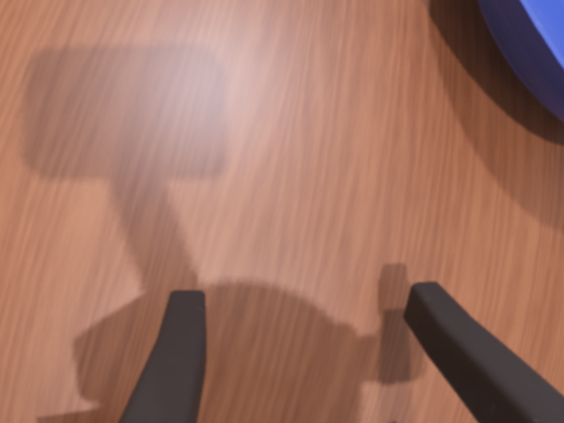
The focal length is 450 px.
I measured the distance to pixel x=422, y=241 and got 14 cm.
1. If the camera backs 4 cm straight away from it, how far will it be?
18 cm.
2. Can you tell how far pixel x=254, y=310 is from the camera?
12.5 cm.
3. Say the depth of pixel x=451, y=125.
14.8 cm.
